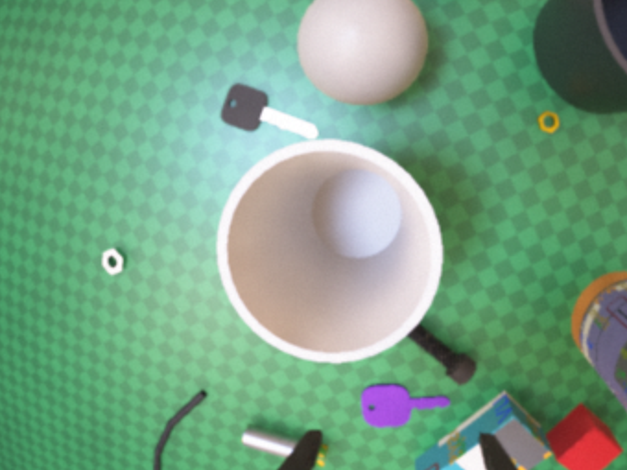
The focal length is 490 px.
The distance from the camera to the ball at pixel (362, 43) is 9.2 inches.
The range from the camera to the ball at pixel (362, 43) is 9.2 inches.
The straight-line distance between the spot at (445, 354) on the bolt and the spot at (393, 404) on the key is 2.3 inches.
